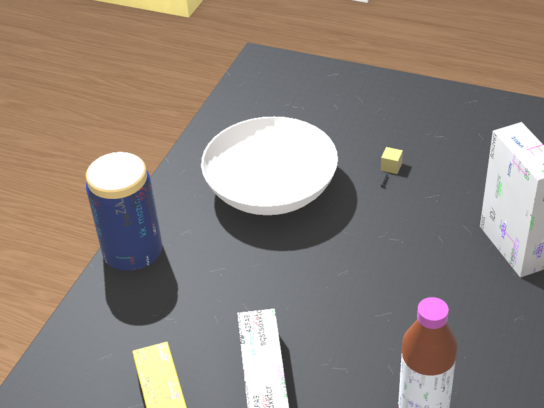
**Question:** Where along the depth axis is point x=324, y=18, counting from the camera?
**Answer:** 338.3 cm from the camera.

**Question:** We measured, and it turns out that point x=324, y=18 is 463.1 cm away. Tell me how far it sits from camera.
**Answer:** That's 463.1 cm.

